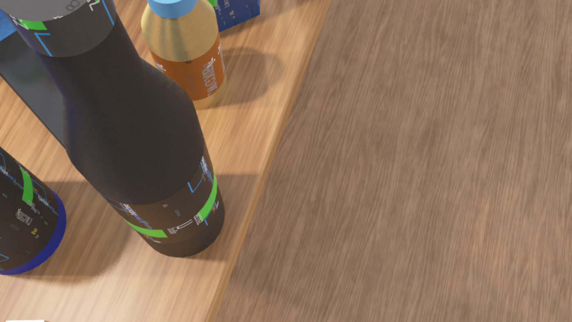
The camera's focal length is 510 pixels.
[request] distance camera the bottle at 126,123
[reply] About 19.5 cm.
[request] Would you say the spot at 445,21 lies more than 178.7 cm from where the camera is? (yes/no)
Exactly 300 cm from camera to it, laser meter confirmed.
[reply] yes
